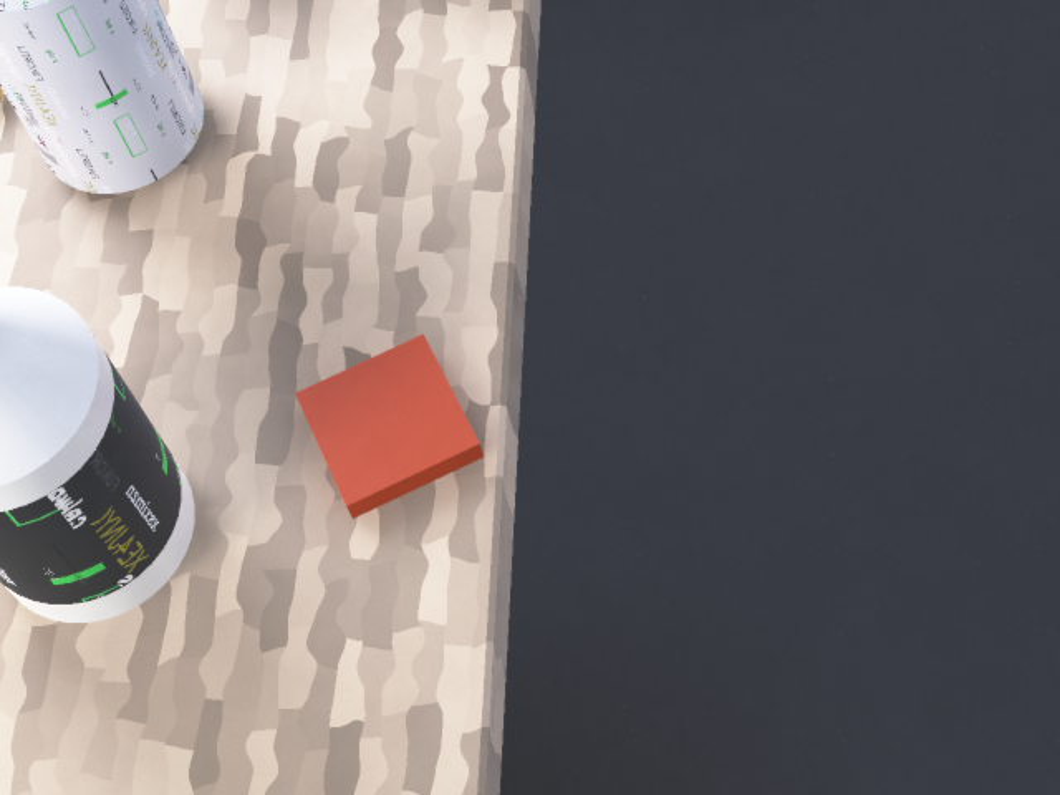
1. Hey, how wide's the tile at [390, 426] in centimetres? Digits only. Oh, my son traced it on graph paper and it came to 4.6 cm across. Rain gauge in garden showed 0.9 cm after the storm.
4.6
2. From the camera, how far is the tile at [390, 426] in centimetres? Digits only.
60.1
